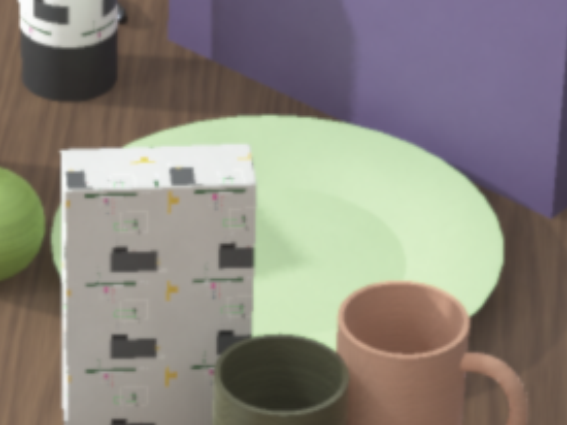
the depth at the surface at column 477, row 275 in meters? 2.02
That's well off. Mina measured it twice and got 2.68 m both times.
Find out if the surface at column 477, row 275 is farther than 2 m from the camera yes
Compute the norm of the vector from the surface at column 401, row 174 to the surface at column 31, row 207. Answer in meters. 0.31
